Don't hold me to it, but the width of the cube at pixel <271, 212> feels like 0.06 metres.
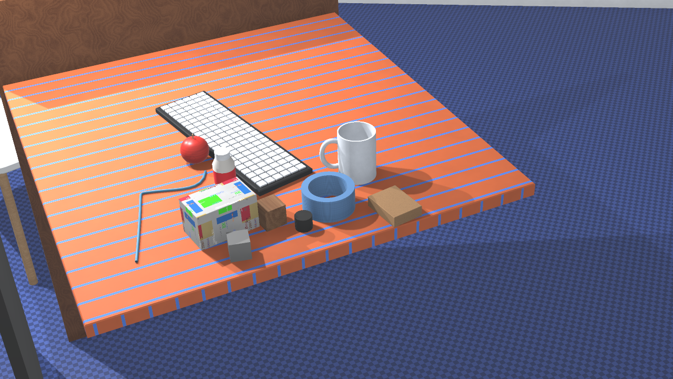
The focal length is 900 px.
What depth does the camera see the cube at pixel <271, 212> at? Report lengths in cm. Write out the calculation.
Physical size ≈ 5.3 cm
Edges: (259, 217), (285, 206)
Size in the image = sqrt((285 - 259)^2 + (217 - 206)^2) = 28 px
Depth = focal length * physical size / size in the image = 900 * 5.3 / 28 = 170.4 cm
